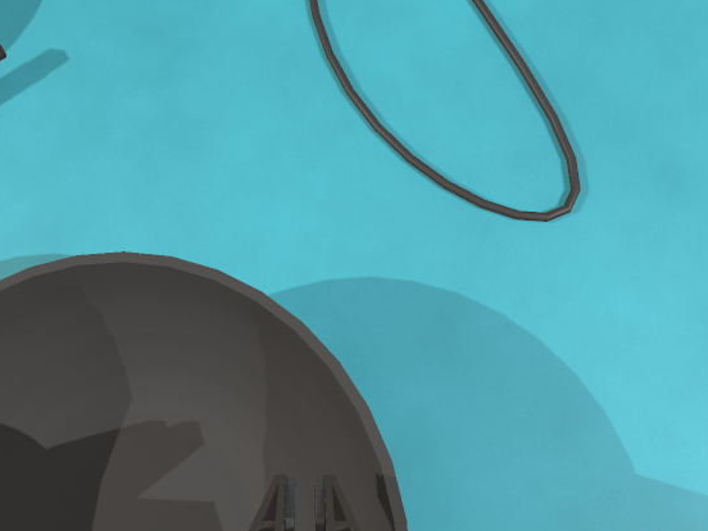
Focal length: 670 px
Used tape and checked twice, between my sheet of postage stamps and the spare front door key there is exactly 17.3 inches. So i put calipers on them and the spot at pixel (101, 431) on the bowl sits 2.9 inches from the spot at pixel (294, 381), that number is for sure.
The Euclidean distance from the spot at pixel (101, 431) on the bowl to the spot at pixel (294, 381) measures 2.9 inches.
